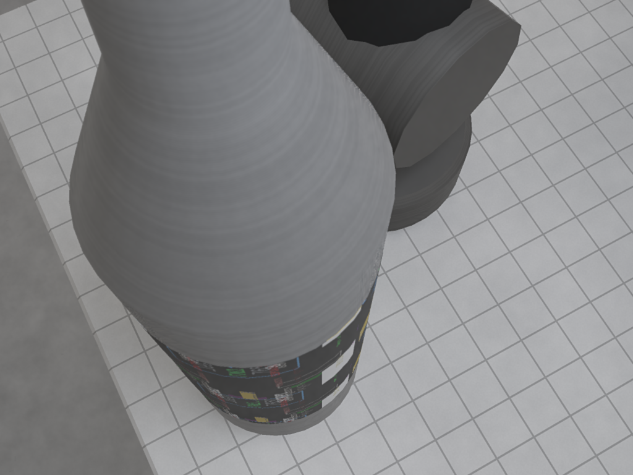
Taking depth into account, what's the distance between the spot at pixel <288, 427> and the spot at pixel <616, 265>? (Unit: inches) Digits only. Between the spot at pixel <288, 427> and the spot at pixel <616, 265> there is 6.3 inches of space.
6.3

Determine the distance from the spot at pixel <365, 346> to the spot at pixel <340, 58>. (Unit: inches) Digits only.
5

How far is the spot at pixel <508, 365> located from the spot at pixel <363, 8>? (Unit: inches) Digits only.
6.4

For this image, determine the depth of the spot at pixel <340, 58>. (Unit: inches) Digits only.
9.6

